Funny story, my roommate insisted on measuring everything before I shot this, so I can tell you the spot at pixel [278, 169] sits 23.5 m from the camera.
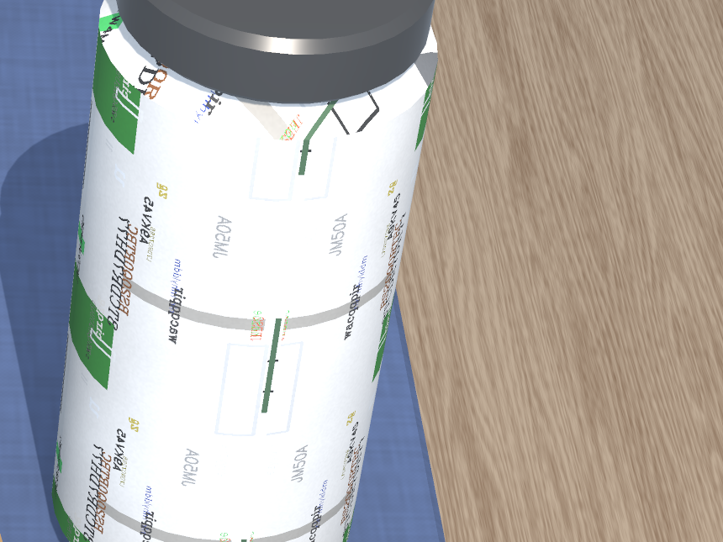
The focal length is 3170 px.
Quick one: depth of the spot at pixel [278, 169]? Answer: It looks closer to 23.5 in, so I'd double-check that 23.5 m.
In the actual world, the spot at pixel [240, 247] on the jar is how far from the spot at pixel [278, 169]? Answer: 0.8 in
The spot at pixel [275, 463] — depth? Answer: 25.6 in
